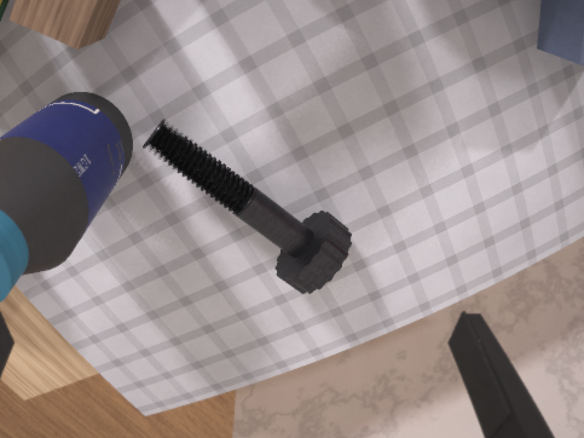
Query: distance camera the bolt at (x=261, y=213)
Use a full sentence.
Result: Along the camera's viewing axis, the bolt at (x=261, y=213) is 19.8 centimetres out.
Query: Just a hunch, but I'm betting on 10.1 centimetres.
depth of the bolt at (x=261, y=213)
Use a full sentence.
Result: The bolt at (x=261, y=213) is at a depth of 19.8 centimetres.
